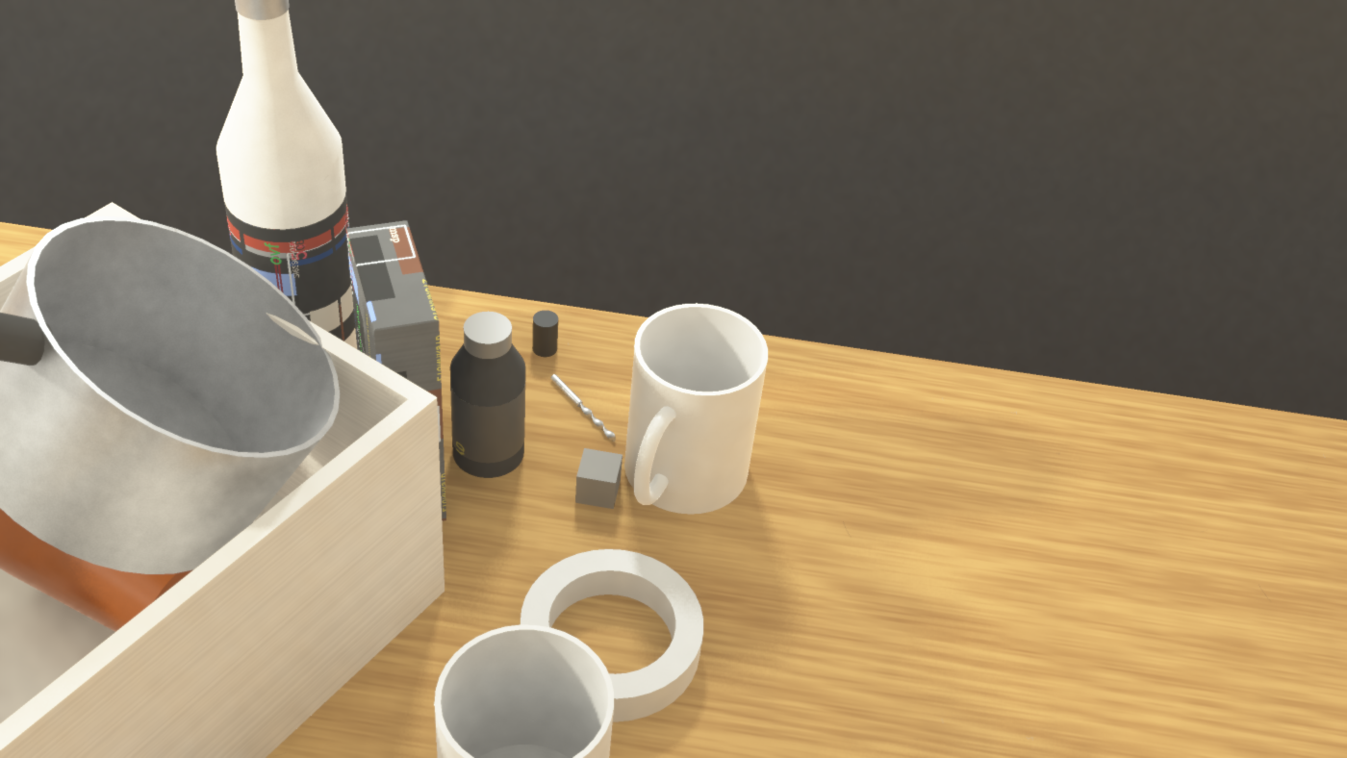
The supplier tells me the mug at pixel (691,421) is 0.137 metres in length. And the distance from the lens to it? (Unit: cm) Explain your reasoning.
Actual span: about 13.7 cm (your figure)
Opposite edges: (687, 512), (705, 304)
Span in the image = sqrt((705 - 687)^2 + (512 - 304)^2) = 209 px
Focal length: about 1510 px
Distance = focal length * actual span / span in the image = 1510 * 13.7 / 209 = 99.0 cm
